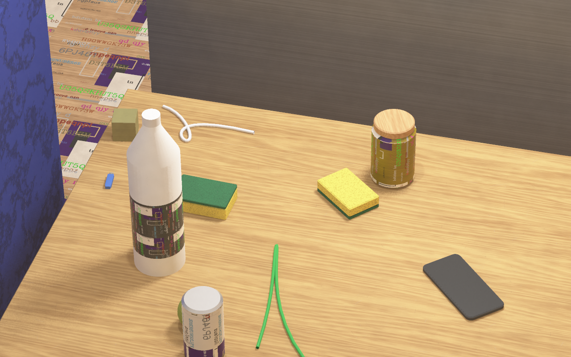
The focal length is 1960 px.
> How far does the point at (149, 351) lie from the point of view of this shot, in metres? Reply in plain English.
The range from the camera to the point at (149, 351) is 3.18 m.
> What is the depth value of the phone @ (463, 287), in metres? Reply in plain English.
The camera depth at the phone @ (463, 287) is 3.29 m.
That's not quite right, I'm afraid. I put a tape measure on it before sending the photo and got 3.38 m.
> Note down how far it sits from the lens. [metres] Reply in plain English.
In camera coordinates, the phone @ (463, 287) has a depth of 3.38 m.
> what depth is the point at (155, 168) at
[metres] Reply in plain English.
The distance between the lens and the point at (155, 168) is 3.27 m.
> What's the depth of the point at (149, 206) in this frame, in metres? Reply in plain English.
Relative to the camera, the point at (149, 206) sits at a depth of 3.32 m.
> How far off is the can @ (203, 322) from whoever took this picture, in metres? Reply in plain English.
The depth of the can @ (203, 322) is 3.18 m.
